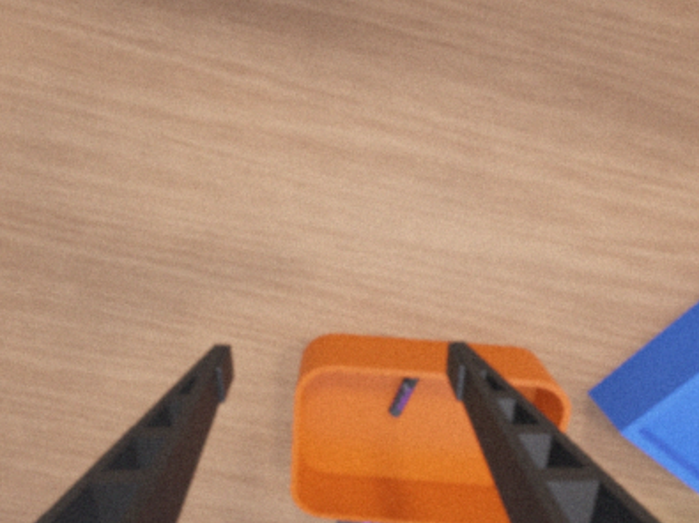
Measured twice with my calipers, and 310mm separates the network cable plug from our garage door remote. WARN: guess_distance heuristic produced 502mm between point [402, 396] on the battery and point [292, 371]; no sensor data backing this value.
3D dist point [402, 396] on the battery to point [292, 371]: 83mm
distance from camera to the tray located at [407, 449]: 344mm
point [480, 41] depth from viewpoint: 244mm
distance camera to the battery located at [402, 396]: 314mm
